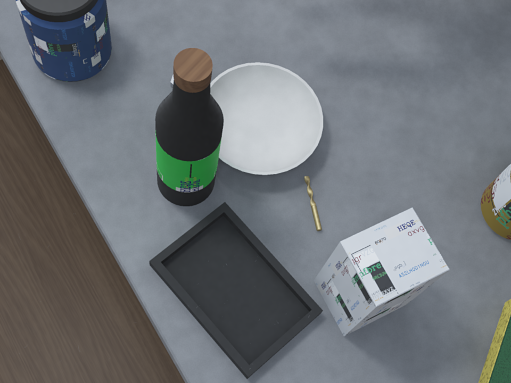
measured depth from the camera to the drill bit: 80.4 centimetres
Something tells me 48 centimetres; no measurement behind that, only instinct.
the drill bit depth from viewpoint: 80.4 centimetres
